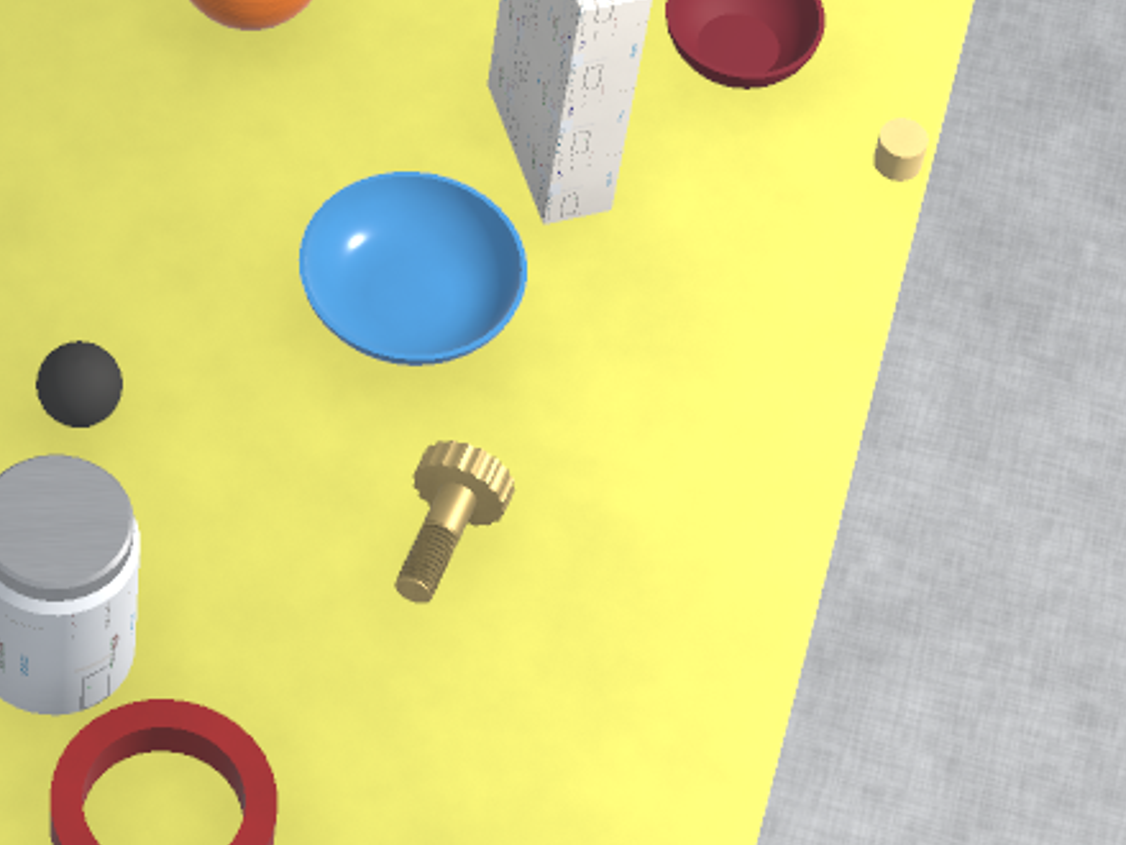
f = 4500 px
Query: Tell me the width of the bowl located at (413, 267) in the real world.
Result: 11 cm
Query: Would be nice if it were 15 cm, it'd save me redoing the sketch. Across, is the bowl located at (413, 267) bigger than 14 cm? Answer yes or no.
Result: No
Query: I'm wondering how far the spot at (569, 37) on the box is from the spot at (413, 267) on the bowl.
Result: 16 cm
